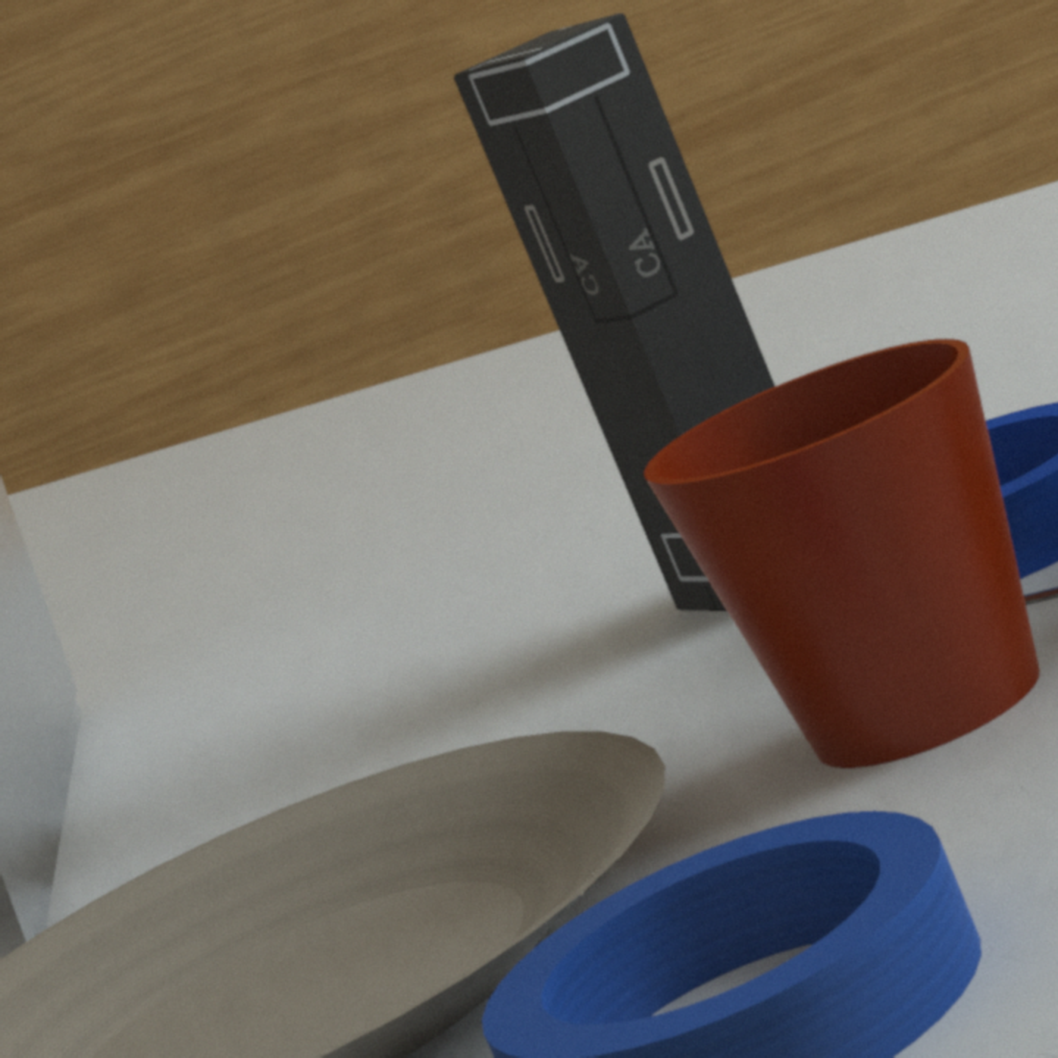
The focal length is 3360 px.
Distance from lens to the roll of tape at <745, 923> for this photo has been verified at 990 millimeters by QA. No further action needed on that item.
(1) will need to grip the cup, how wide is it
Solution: 98 millimeters
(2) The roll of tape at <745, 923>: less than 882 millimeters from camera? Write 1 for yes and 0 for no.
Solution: 0
